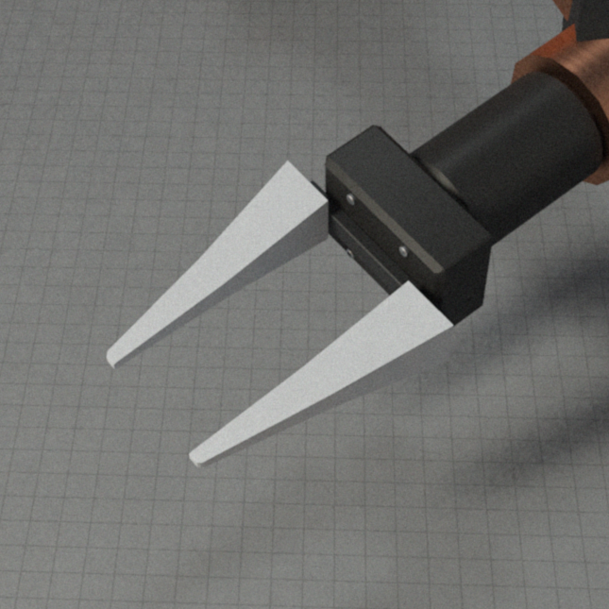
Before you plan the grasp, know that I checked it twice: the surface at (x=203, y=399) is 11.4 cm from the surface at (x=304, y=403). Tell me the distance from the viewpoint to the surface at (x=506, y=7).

The depth is 75.4 cm.

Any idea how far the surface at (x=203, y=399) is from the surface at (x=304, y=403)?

I get 11.4 cm.

